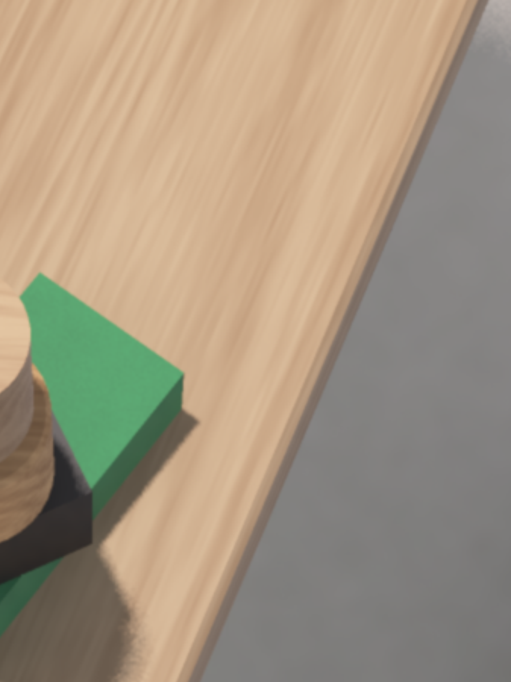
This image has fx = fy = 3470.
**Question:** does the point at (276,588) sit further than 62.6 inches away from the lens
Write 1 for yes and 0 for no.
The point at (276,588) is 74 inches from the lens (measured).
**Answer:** 1

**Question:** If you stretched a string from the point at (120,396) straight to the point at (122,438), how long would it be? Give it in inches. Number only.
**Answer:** 0.4

